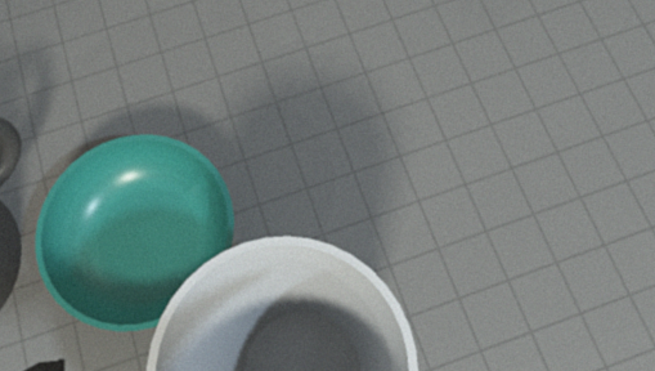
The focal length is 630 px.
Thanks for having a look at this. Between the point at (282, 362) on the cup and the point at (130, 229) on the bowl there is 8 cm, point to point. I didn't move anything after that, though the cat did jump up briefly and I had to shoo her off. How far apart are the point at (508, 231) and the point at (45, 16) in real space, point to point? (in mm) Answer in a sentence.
The Euclidean distance from the point at (508, 231) to the point at (45, 16) measures 226 millimeters.
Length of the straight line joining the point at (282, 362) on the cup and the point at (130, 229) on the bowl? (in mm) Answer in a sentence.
A string stretched from the point at (282, 362) on the cup to the point at (130, 229) on the bowl would measure 80 millimeters.
